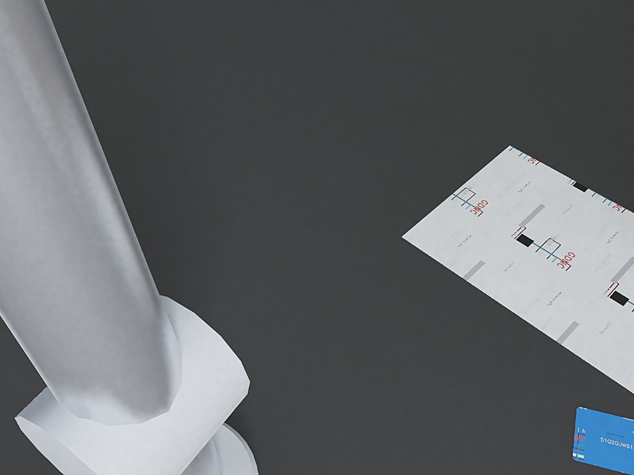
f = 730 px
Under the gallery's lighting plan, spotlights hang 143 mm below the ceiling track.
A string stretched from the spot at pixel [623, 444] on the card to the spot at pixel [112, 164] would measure 657 mm.
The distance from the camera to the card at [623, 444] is 652 mm.
